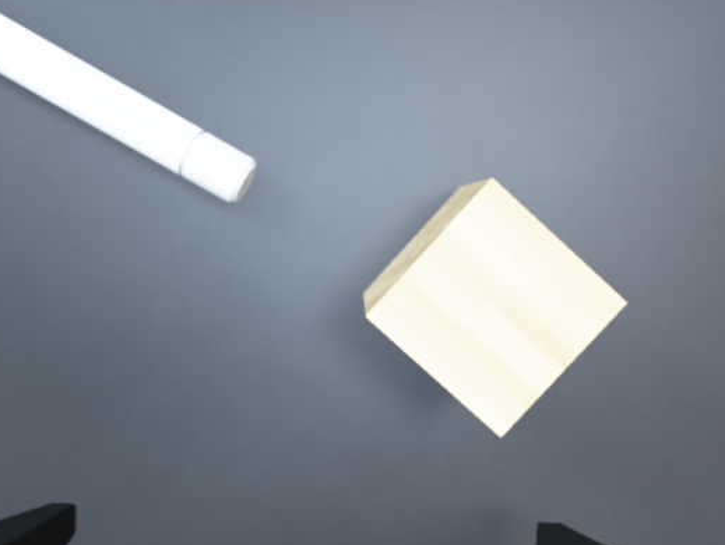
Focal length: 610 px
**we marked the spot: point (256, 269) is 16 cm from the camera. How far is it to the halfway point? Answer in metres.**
0.08 meters.

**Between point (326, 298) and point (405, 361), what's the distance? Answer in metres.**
0.027 meters.

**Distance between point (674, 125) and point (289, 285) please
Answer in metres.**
0.108 meters.

